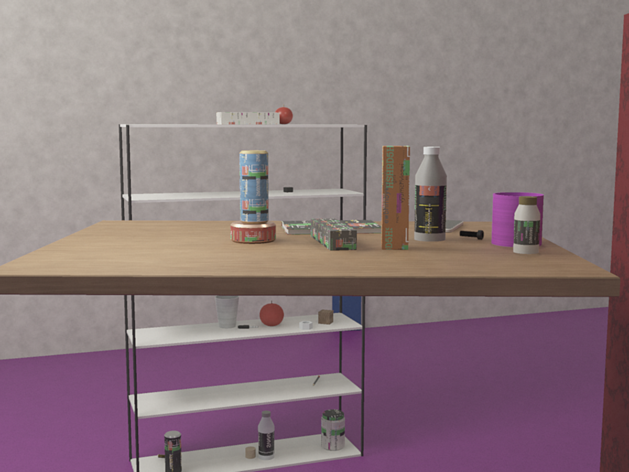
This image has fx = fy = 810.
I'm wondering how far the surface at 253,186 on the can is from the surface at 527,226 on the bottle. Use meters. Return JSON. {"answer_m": 0.49}
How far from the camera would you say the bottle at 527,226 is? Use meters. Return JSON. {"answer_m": 1.37}
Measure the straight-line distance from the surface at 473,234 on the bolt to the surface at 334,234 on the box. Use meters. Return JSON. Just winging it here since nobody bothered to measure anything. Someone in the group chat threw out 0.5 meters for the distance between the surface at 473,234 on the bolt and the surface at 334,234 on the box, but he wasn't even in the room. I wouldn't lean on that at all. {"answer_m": 0.3}
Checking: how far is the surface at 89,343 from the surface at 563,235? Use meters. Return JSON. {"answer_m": 2.8}
